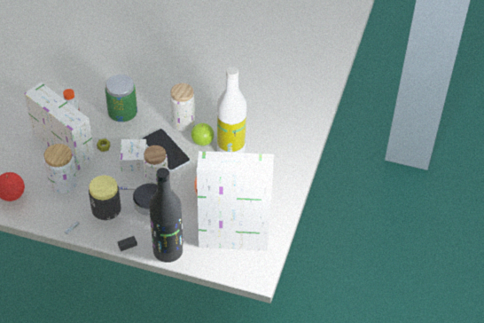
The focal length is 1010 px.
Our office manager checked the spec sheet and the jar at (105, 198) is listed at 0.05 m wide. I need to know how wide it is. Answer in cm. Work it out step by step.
Physical size ≈ 5.0 cm (as stated)
So the width is 5.0 cm.
